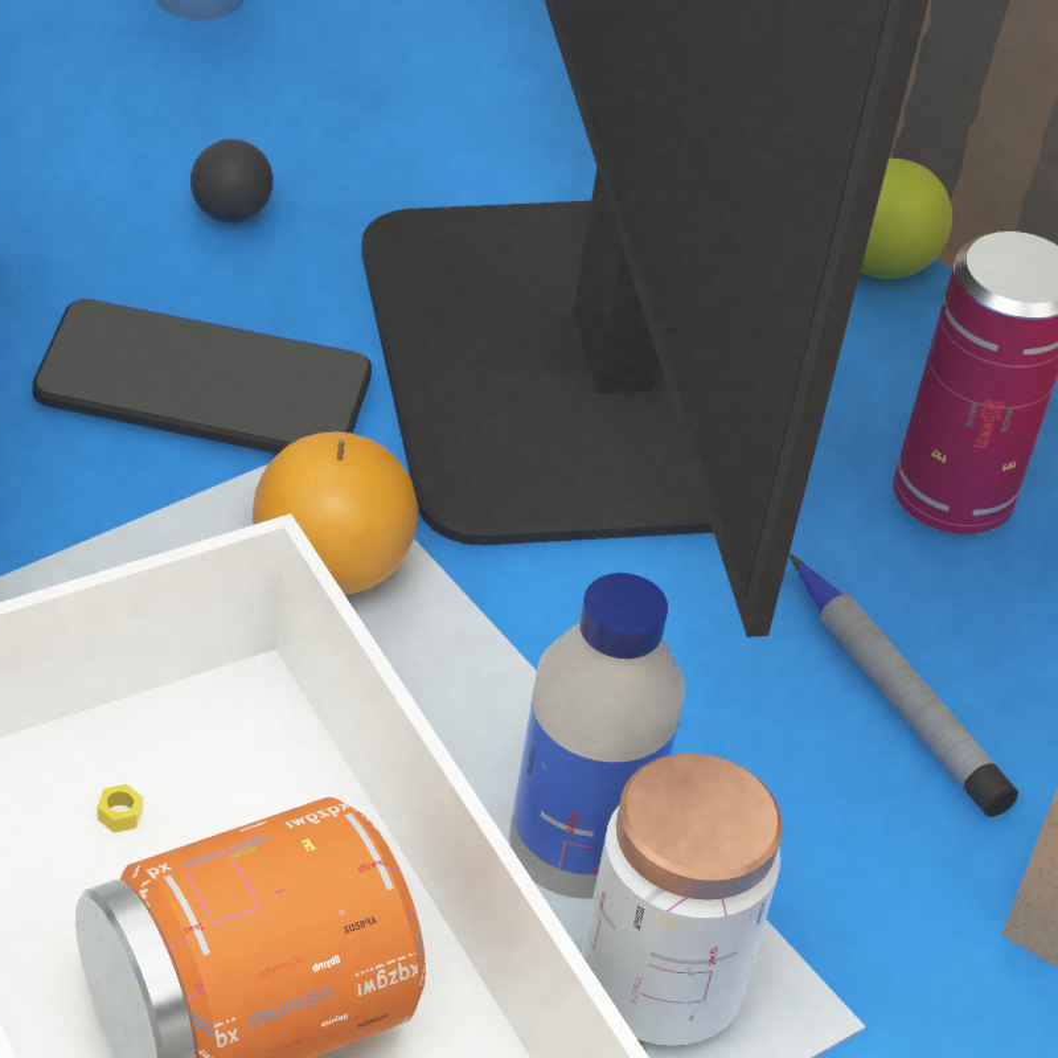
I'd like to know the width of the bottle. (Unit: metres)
0.053 m
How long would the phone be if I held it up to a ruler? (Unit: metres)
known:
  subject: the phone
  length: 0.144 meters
0.144 m
